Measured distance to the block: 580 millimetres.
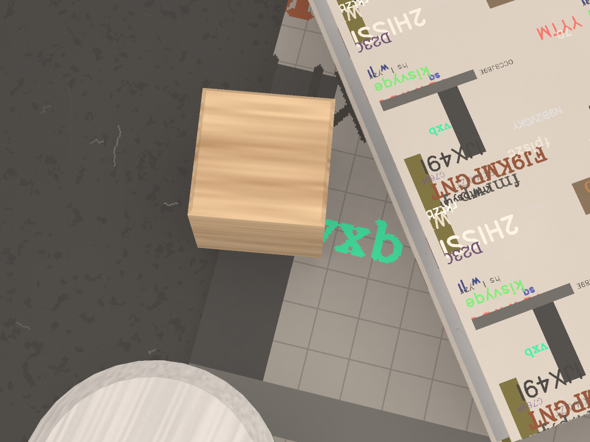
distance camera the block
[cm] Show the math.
Distance from the camera = 58.0 cm (from the question)
So the depth is 58.0 cm.
